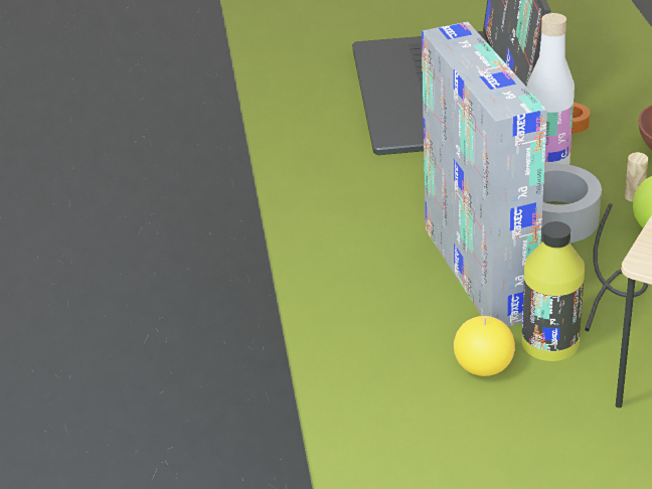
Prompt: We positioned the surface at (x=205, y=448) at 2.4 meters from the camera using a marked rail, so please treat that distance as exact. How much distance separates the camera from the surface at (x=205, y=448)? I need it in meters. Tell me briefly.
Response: According to the information above, 2.4 meters.

